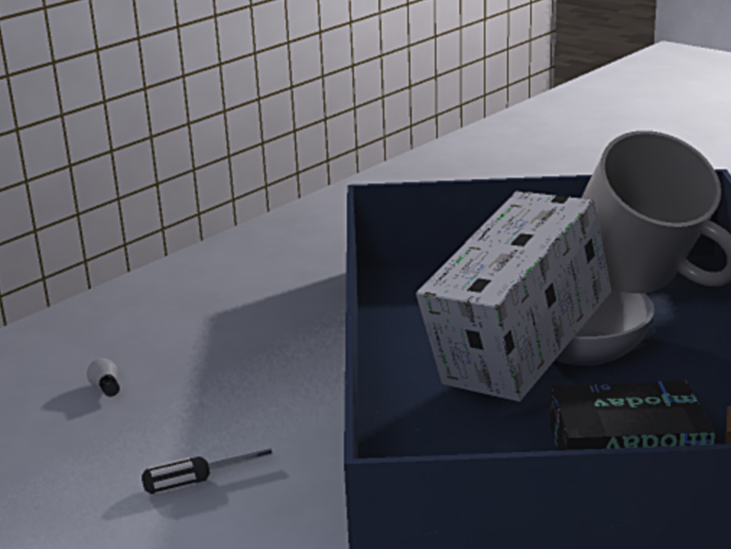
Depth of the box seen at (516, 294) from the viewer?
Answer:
The box seen at (516, 294) is at a depth of 79.5 cm.
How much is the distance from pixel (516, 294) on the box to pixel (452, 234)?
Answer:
The segment joining pixel (516, 294) on the box and pixel (452, 234) has a length of 25.9 cm.
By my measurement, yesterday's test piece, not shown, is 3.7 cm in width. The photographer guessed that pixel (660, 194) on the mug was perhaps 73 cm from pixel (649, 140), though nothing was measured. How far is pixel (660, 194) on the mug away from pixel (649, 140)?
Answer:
Between pixel (660, 194) on the mug and pixel (649, 140), the distance is 5.1 cm.
